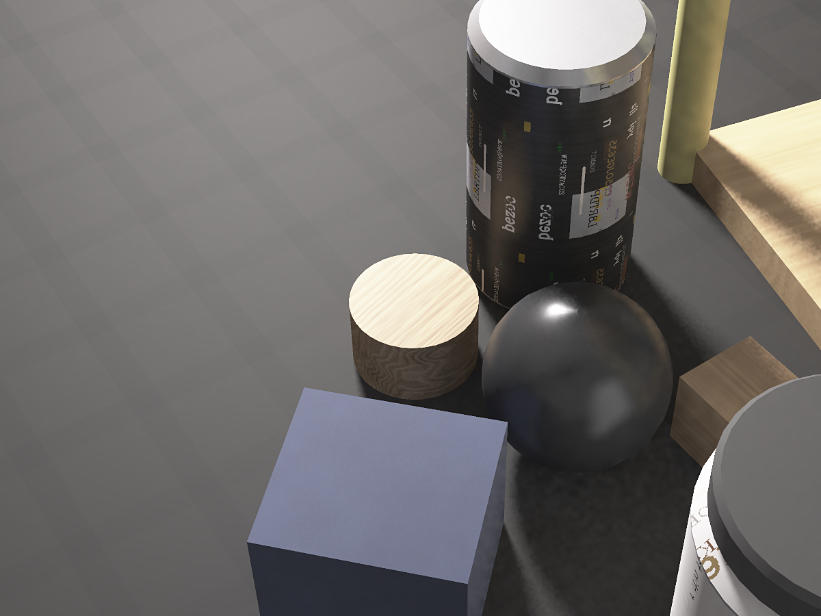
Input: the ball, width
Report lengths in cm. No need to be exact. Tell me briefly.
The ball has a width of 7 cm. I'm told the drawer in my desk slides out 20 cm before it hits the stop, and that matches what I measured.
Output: From what you told me, 7 cm.
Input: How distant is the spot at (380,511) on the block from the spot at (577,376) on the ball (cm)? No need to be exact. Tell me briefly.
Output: 9 cm
